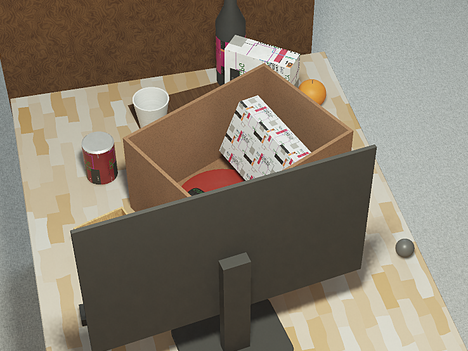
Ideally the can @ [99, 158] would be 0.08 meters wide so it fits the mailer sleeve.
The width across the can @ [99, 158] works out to 0.07 meters.
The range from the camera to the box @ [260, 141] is 2.29 meters.
